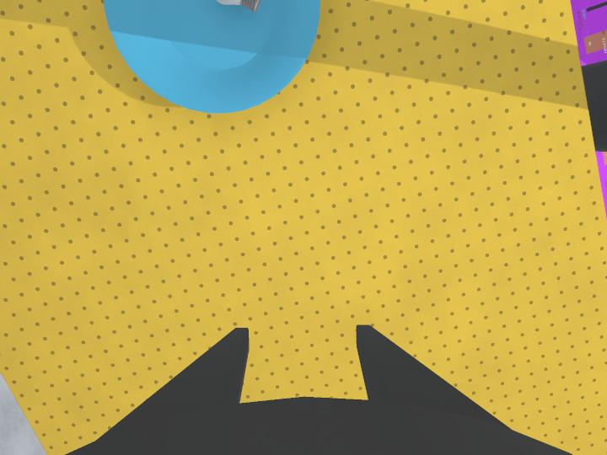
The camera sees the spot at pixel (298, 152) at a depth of 33 centimeters.
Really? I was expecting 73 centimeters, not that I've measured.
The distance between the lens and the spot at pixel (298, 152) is 33 centimeters.
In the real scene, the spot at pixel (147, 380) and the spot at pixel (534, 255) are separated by 37 centimeters, point to point.
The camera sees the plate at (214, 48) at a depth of 31 centimeters.
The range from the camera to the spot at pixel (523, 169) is 35 centimeters.
